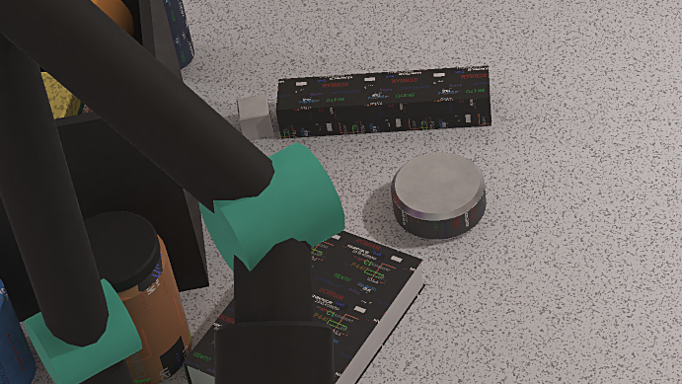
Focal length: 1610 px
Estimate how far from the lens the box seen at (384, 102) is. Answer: 1.526 m
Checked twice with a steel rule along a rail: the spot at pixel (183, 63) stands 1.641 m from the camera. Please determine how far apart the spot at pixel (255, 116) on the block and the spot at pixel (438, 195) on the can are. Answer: 0.215 m
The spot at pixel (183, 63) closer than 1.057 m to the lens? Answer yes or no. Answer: no
